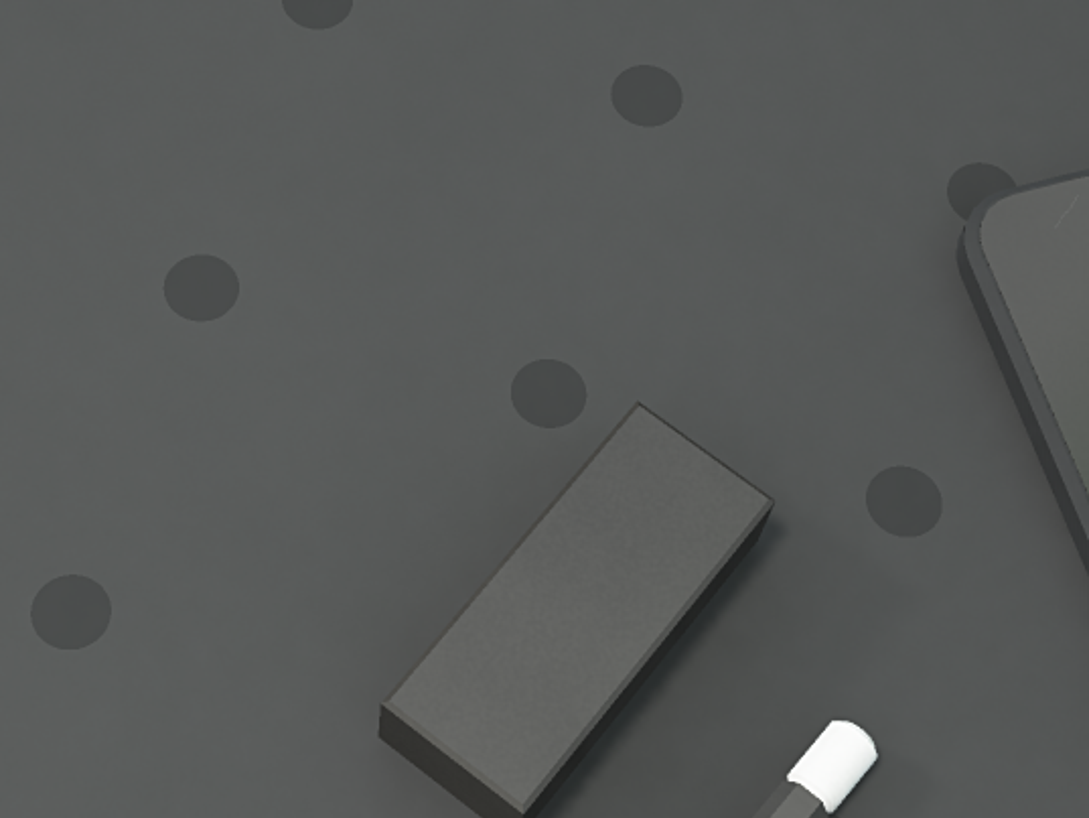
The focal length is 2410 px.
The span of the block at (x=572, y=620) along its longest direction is 6cm.
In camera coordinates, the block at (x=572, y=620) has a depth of 32.7cm.
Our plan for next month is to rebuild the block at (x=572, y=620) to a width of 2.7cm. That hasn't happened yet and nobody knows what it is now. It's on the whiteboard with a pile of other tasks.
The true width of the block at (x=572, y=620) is 2.5cm.
